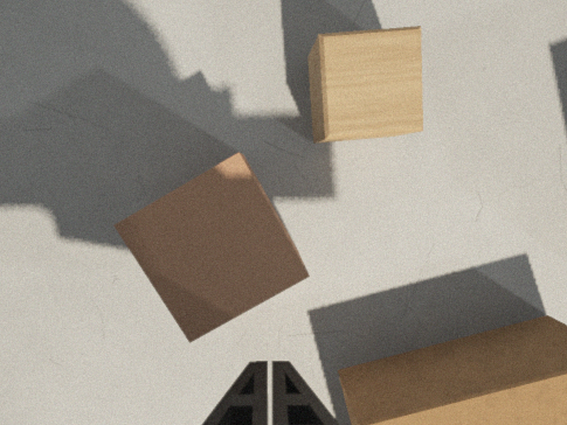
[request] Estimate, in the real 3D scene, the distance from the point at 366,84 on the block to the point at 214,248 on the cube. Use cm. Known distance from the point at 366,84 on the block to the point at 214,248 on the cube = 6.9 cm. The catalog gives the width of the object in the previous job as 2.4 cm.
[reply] 6.9 centimeters
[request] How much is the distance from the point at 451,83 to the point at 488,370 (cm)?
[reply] about 10.8 centimeters
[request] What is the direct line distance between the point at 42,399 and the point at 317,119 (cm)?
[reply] about 16.1 centimeters
